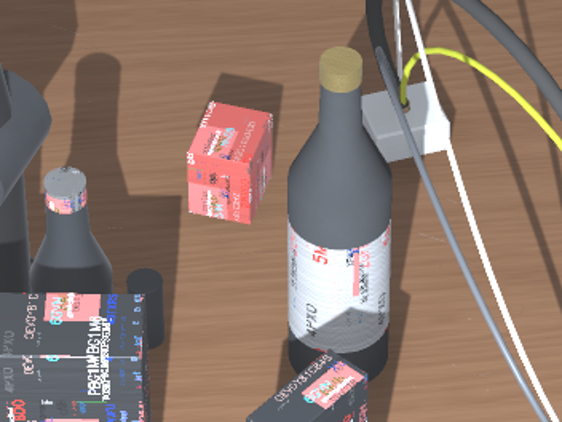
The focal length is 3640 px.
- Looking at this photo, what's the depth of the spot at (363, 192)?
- 2.62 metres
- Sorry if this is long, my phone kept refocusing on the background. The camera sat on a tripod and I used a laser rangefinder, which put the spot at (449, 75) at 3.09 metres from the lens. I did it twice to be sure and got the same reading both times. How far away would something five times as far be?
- 15.45 metres
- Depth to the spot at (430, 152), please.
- 3.02 metres
